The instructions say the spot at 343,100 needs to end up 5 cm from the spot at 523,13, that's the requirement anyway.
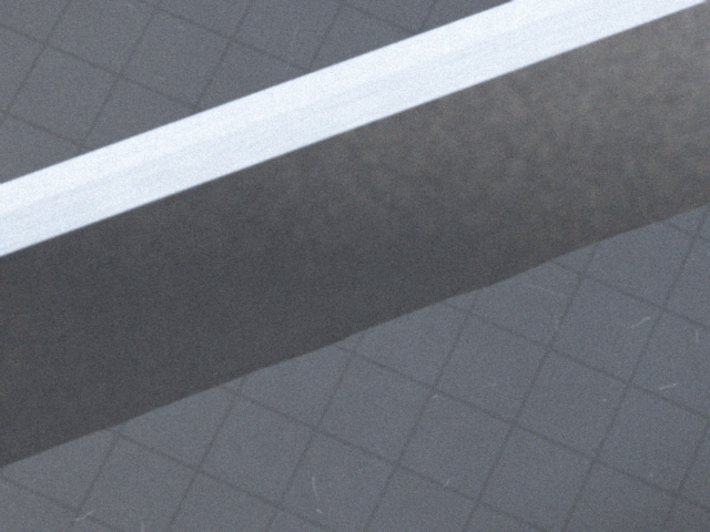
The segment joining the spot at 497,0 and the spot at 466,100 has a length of 40.1 cm.
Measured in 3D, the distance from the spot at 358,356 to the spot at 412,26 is 13.9 cm.
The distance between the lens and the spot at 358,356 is 97 cm.
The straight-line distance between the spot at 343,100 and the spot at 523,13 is 4.9 cm.
